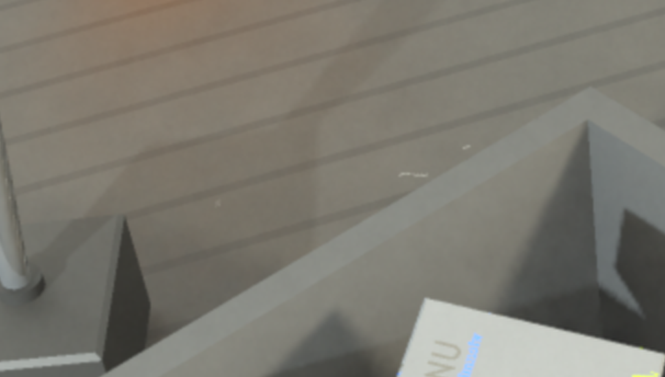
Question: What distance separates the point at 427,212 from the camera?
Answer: around 50.3 centimeters

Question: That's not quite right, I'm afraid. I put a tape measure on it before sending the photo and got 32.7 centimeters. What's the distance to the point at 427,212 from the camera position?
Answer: 32.7 centimeters

